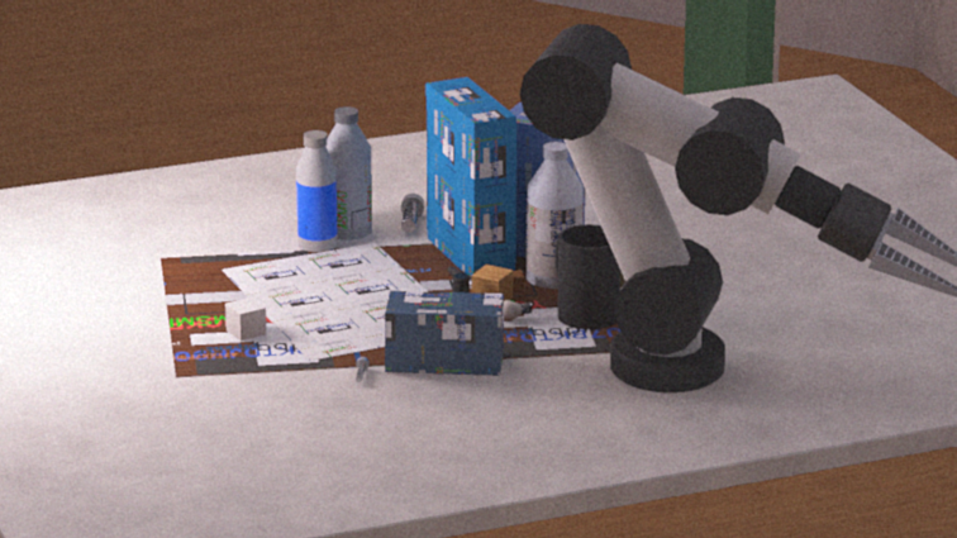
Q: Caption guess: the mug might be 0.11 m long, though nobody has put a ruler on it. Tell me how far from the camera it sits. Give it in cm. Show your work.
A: True span ≈ 13.0 cm
Opposite edges: (587, 224), (587, 328)
Span in the image = 328 − 224 = 104 px
Focal length ≈ 3400 px
Distance = focal length × true span / span in the image = 3400 × 13.0 / 104 = 425.0 cm
